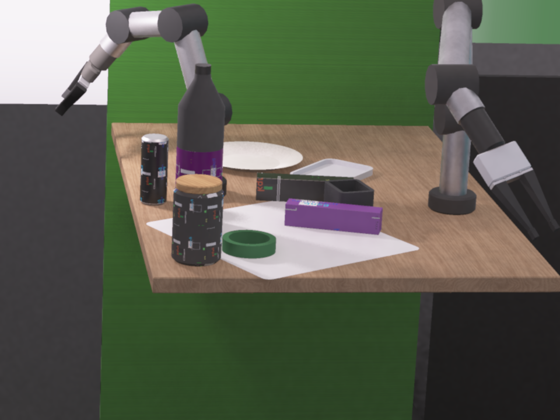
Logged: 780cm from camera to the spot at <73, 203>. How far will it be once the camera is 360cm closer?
420cm.
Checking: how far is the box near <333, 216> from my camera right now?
426cm.
